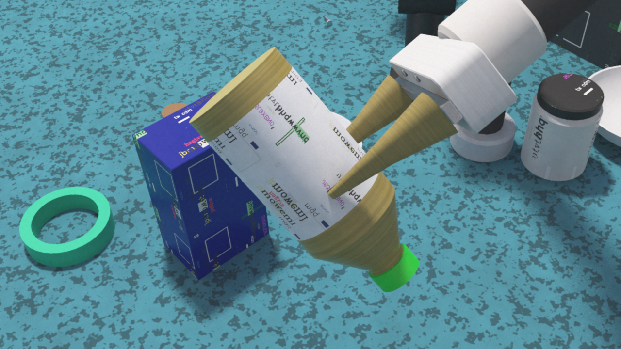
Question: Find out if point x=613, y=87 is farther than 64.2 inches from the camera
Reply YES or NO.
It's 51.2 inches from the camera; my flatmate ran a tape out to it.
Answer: NO

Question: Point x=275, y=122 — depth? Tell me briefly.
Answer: The camera is 21 inches from point x=275, y=122.

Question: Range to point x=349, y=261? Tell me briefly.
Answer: The depth is 22.9 inches.

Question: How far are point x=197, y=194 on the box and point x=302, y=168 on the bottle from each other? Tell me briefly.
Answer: Straight line: 17.3 inches.

